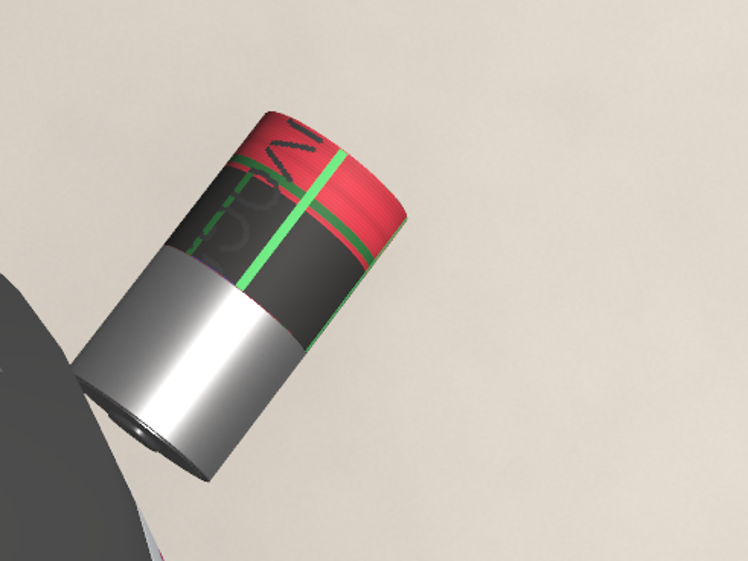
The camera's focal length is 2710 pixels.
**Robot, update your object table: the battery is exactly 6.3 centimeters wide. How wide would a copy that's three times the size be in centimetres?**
18.9 cm.

